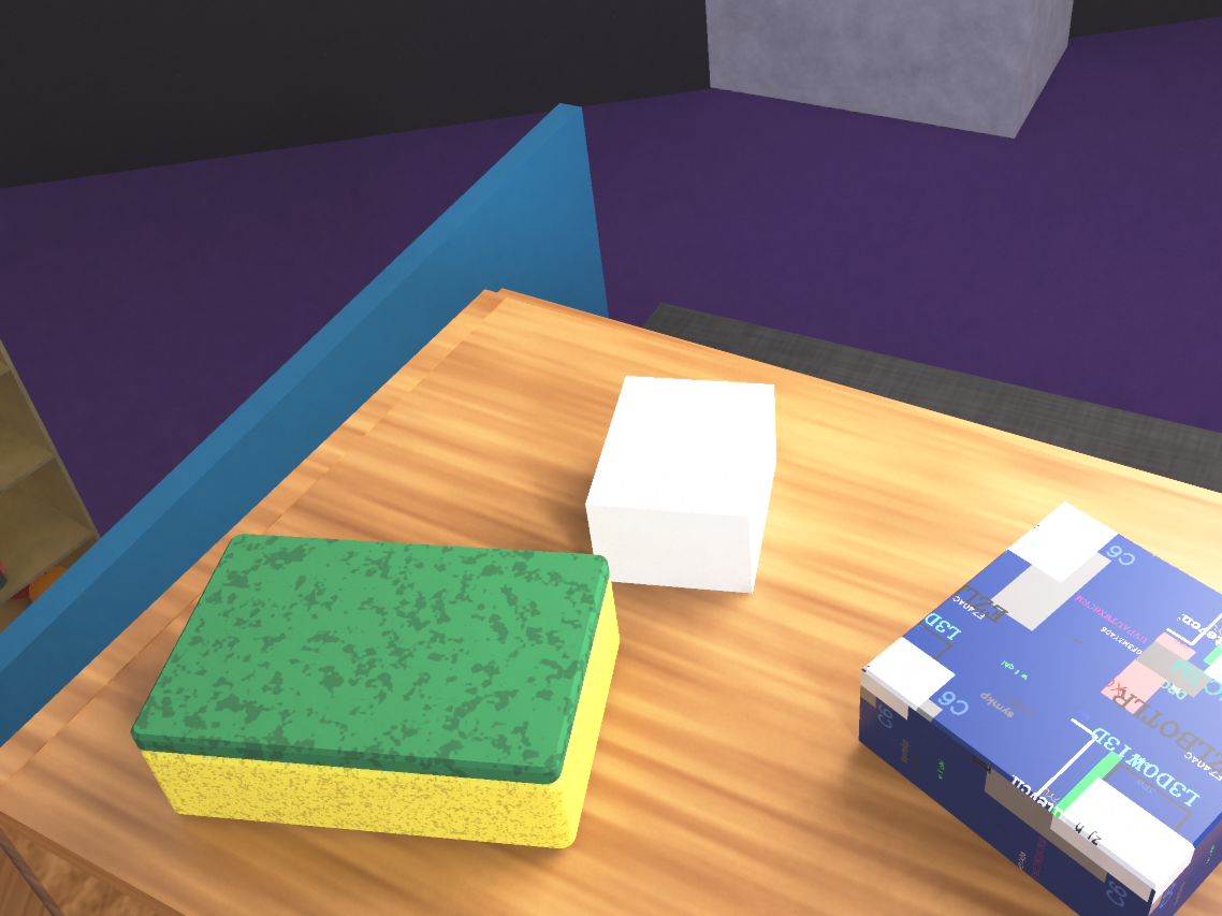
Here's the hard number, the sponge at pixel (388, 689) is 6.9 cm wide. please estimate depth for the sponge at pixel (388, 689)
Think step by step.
Real span ≈ 6.9 cm (from the question)
Endpoints: (362, 829), (388, 542)
Span in pixels = √((388 - 362)² + (829 - 542)²) = 288 px
Focal length ≈ 1370 px
Depth = focal length · real span / span in pixels = 1370 · 6.9 / 288 = 32.8 cm
